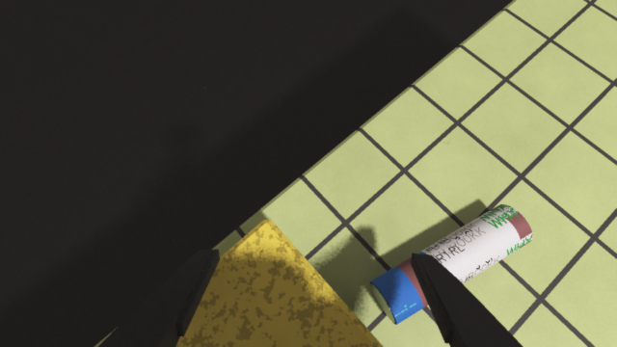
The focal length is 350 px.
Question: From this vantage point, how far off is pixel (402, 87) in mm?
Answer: 1075

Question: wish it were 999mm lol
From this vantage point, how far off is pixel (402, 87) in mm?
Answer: 1075

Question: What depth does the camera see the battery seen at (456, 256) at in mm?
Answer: 135

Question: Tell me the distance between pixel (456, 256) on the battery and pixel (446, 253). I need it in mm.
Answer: 4

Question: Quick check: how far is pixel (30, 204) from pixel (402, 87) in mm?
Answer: 1115

